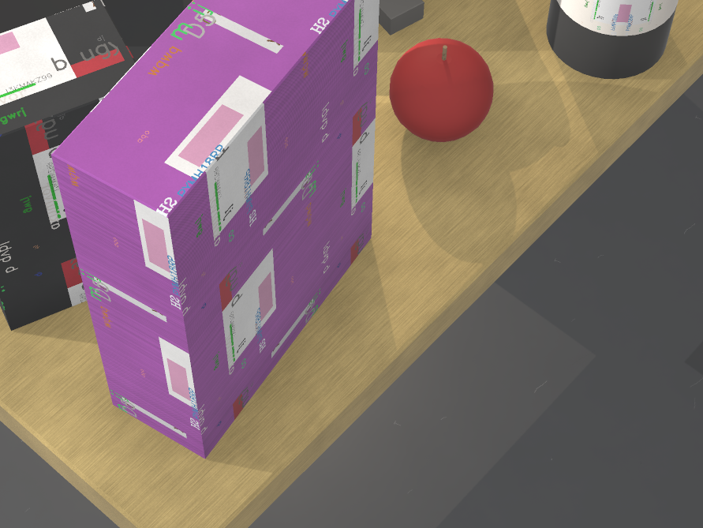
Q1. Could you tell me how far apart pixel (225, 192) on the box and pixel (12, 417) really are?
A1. About 9.3 inches.

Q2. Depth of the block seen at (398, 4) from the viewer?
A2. About 38.9 inches.

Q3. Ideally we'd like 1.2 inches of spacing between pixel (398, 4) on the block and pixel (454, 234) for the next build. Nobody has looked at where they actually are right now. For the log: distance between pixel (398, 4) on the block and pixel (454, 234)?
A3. About 6.6 inches.

